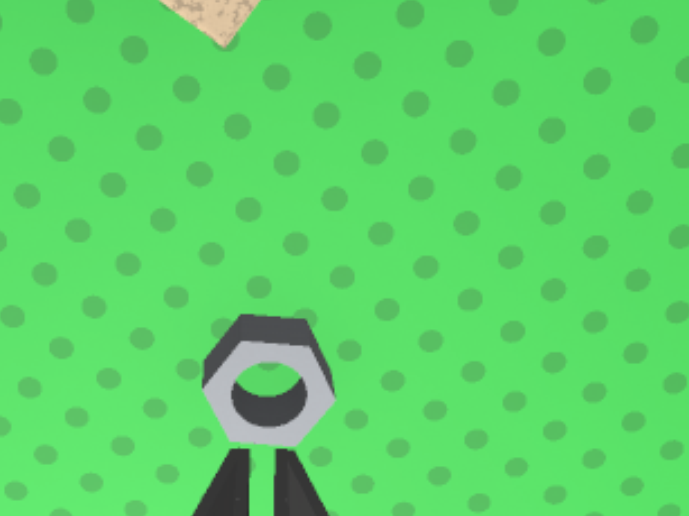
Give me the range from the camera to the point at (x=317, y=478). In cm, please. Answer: 20.3
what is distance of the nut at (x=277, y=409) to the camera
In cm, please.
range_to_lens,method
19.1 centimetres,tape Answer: 19.1
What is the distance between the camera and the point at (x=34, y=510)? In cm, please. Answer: 20.1
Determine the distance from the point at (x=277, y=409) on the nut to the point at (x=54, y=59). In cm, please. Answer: 6.9
